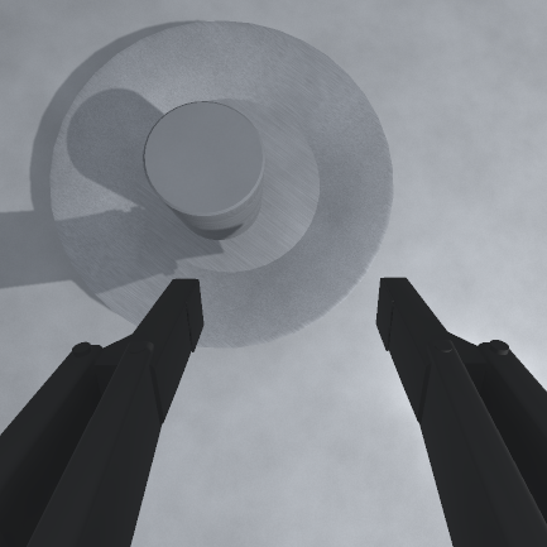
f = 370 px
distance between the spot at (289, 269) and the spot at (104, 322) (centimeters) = 11.9
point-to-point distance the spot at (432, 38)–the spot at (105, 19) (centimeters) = 23.7
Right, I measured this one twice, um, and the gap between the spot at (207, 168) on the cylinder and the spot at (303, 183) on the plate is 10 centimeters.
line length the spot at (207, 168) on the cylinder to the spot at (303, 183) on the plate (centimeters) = 10
